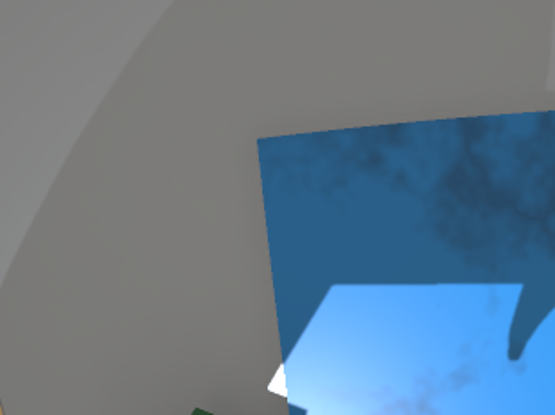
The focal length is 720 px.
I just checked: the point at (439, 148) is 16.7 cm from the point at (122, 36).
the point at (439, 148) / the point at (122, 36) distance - 16.7 cm.
